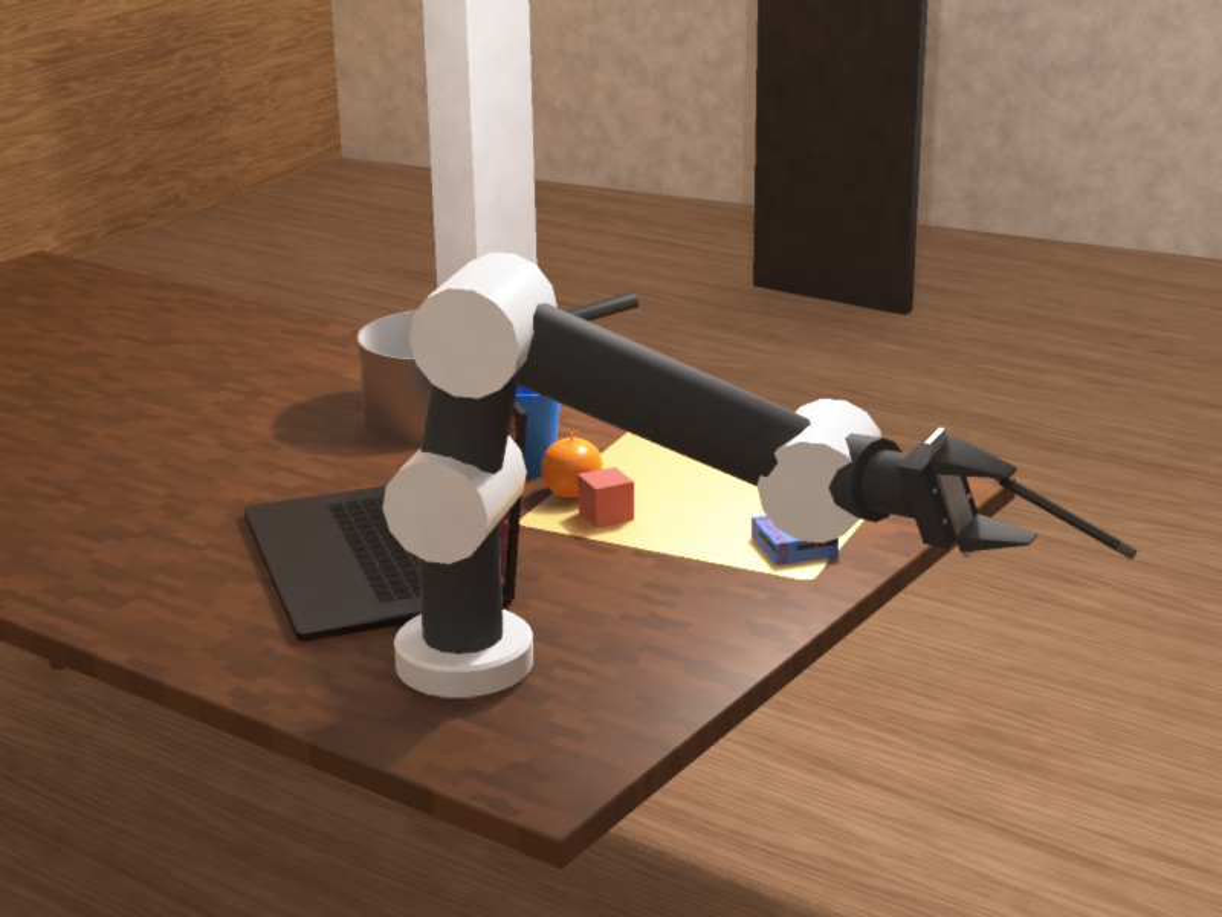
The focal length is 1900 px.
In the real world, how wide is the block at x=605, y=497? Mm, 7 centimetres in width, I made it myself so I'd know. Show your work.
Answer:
Physical size: about 7.0 cm (from the question)
So the width is 7.0 cm.
